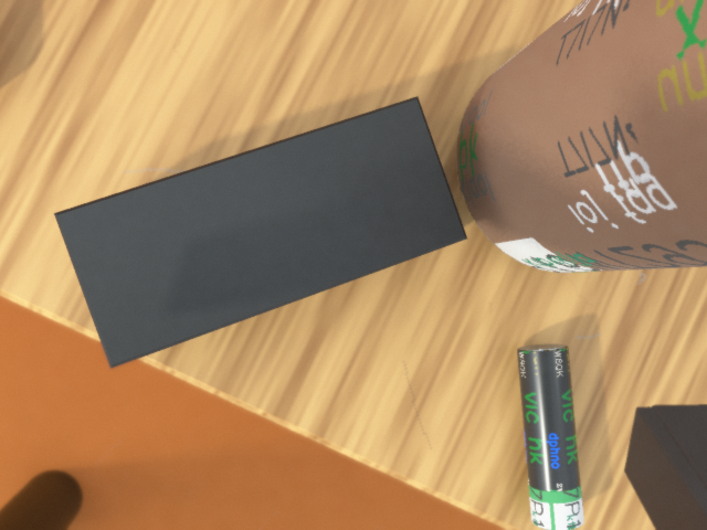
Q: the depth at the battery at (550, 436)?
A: 0.192 m
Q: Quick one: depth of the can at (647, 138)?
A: 0.113 m
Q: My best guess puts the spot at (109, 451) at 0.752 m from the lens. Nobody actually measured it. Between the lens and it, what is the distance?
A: 1.08 m
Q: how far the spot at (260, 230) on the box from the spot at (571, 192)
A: 0.069 m
